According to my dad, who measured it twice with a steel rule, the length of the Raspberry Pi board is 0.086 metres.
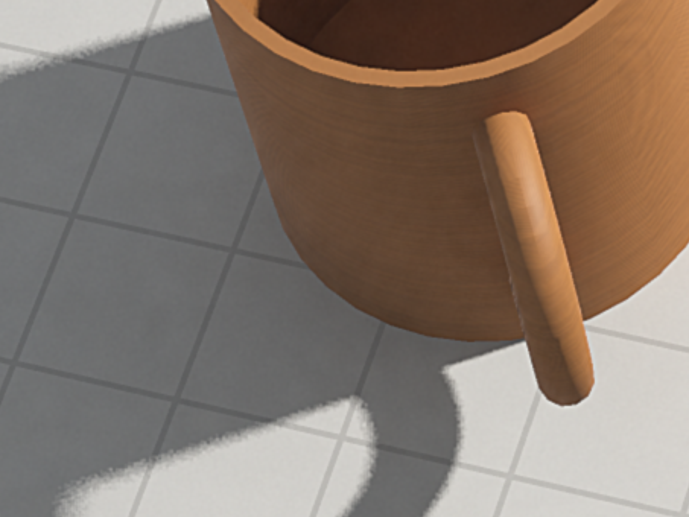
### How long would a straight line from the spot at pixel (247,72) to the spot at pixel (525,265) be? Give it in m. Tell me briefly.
Just about 0.064 metres.

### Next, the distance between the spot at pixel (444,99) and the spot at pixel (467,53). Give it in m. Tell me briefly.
They're about 0.1 metres apart.

